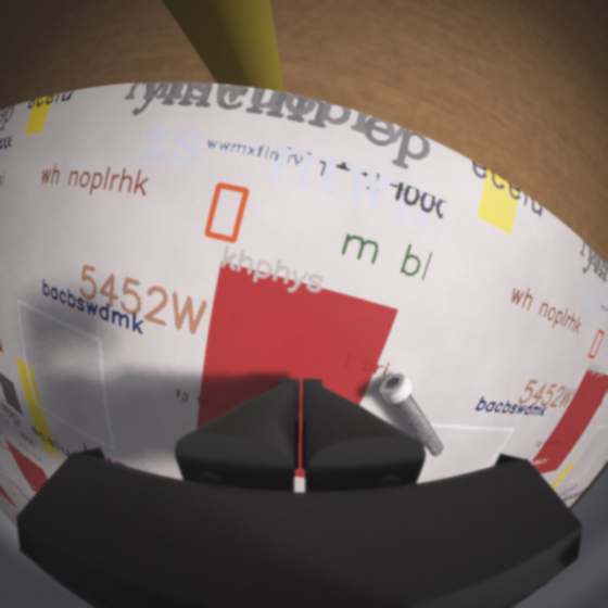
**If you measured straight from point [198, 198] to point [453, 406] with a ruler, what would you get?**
Straight-line distance, point [198, 198] to point [453, 406]: 146 mm.

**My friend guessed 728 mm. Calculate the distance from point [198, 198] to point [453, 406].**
The Euclidean distance from point [198, 198] to point [453, 406] measures 146 mm.

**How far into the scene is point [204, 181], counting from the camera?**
Point [204, 181] has a depth from the camera of 89 mm.

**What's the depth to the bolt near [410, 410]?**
Measured from the camera, the bolt near [410, 410] is 104 mm away.

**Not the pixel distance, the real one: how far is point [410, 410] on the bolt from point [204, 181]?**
Measured in 3D, the distance from point [410, 410] on the bolt to point [204, 181] is 122 mm.

